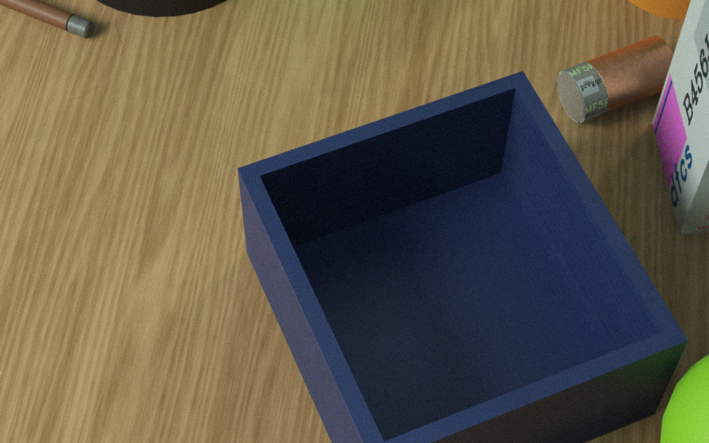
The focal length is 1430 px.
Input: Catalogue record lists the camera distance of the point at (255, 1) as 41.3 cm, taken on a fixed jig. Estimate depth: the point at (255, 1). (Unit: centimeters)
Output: 41.3 cm
